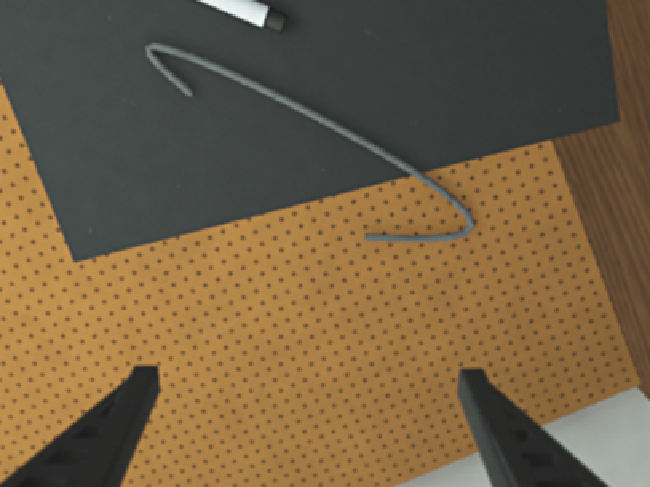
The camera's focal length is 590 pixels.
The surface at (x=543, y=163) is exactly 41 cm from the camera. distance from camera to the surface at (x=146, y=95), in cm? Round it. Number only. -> 38
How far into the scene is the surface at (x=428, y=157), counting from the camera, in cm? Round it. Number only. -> 41
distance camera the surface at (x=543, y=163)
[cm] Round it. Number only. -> 41
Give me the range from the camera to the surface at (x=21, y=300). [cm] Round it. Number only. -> 43
